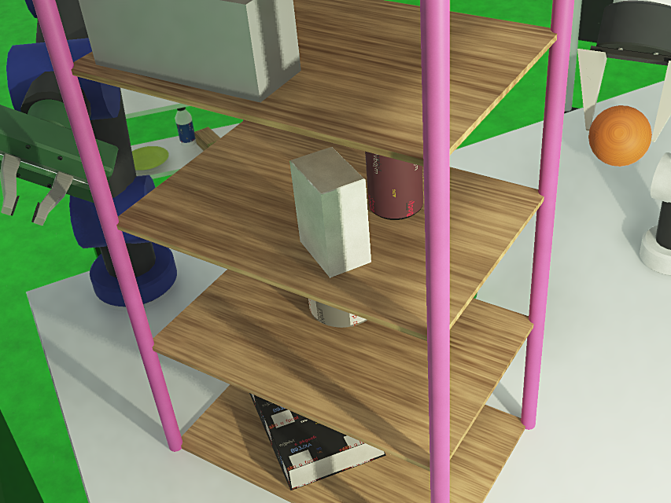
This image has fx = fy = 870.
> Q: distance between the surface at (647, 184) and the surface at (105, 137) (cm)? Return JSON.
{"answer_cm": 86.7}
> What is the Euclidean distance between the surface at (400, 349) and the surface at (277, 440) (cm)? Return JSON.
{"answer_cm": 20}
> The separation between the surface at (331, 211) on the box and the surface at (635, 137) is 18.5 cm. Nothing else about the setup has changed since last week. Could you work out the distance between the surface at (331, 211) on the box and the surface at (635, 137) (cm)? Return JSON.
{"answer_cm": 18.5}
